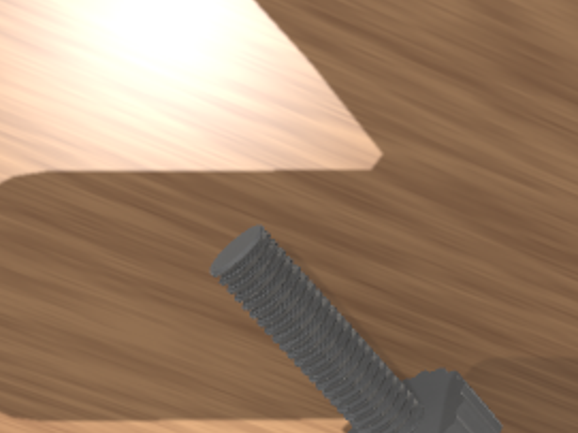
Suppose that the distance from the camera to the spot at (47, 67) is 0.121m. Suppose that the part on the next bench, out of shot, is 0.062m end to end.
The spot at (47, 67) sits 0.121m from the camera.
